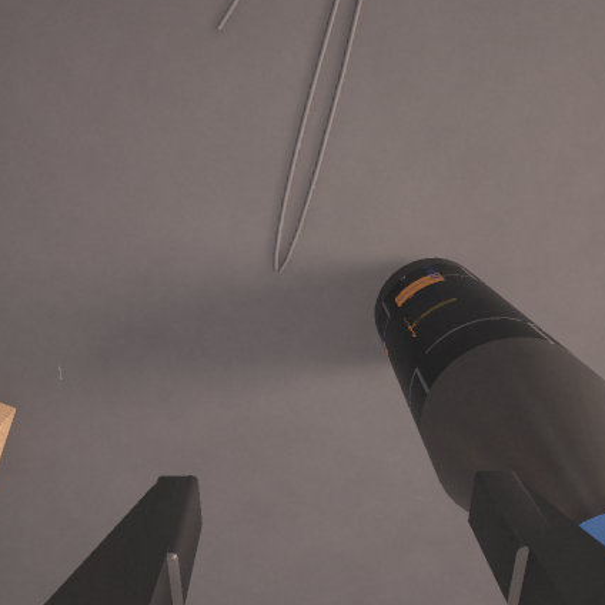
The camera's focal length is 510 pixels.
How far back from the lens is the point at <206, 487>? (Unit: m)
I'd estimate 0.335 meters.

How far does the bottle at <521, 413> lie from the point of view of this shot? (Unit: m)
Depth: 0.147 meters.

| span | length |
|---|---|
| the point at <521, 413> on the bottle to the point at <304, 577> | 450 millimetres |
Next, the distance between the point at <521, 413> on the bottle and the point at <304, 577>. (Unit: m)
According to the information above, 0.45 meters.

